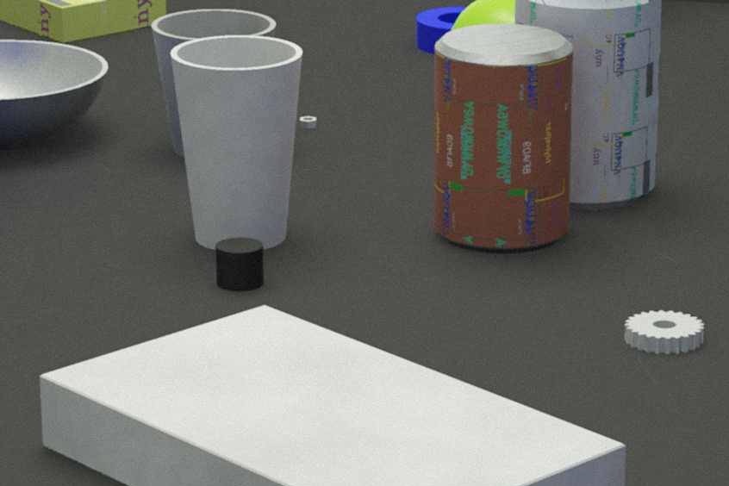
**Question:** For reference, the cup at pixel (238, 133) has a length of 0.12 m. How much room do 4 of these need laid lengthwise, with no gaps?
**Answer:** 0.48 m

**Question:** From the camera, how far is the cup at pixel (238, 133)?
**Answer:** approximately 1.57 m

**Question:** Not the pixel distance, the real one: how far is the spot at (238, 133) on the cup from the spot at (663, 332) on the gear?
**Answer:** approximately 0.28 m

